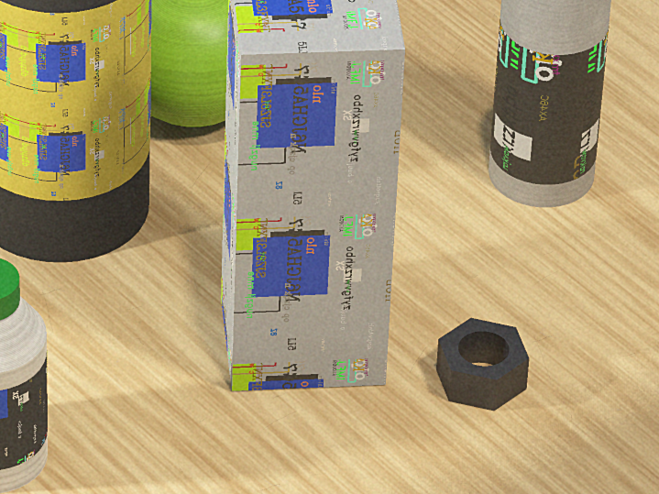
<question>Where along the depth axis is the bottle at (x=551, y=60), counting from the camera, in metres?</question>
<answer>2.18m</answer>
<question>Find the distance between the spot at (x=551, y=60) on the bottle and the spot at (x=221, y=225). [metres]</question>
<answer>0.18m</answer>
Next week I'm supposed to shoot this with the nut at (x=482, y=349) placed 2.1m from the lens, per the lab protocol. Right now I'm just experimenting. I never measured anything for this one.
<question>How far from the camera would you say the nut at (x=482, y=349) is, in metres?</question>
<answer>2.15m</answer>
